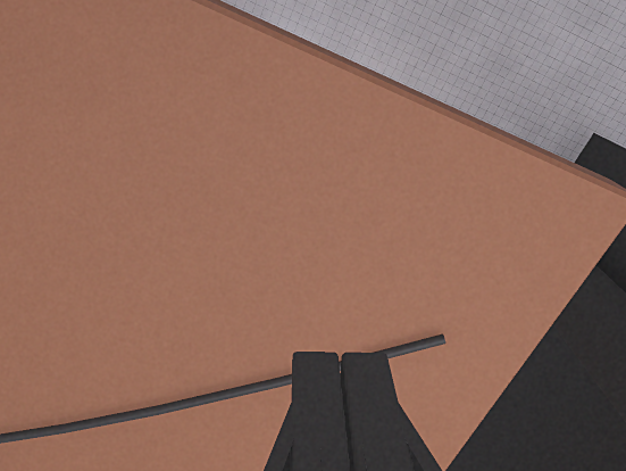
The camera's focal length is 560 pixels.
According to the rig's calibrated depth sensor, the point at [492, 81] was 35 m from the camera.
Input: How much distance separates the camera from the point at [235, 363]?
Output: I'd estimate 9.8 inches.
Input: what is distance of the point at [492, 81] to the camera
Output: 35 m can't be right. It looks like about 34.6 inches.
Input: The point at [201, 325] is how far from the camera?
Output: Roughly 9.5 inches from the viewpoint.
